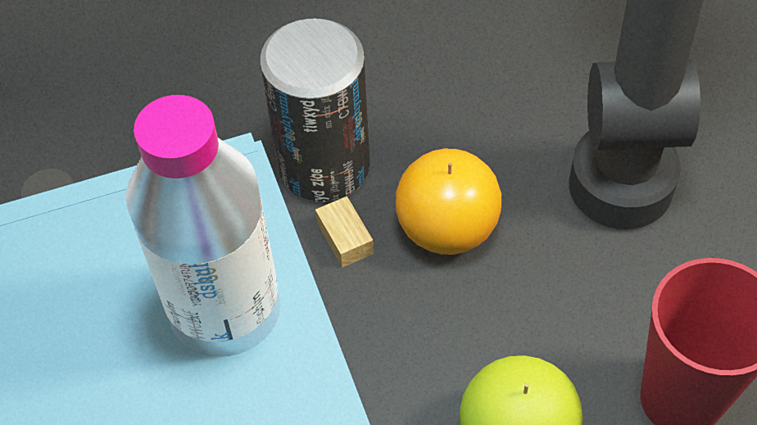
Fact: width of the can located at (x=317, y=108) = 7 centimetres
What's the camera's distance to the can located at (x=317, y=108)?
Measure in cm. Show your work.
Actual size = 7.0 cm (as stated)
Edge pixels: (269, 113), (366, 107)
Size in pixels = sqrt((366 - 269)^2 + (113 - 107)^2) = 97 px
Focal length ≈ 1190 px
Distance = focal length * actual size / size in pixels = 1190 * 7.0 / 97 = 85.9 cm
